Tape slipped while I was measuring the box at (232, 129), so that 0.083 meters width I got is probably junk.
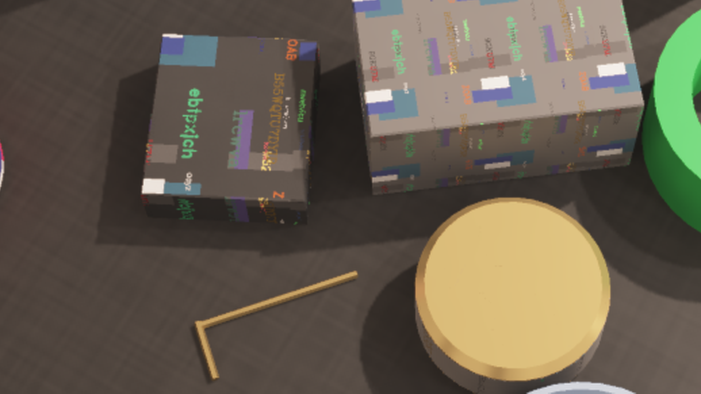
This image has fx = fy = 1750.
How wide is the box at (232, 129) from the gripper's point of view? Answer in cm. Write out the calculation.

Distance from the camera: about 80.4 cm
Opposite edges: (150, 125), (314, 132)
Size in the image = sqrt((314 - 150)^2 + (132 - 125)^2) = 164 px
Real size = distance from the camera * size in the image / focal length = 80.4 * 164 / 1750 = 7.5 cm
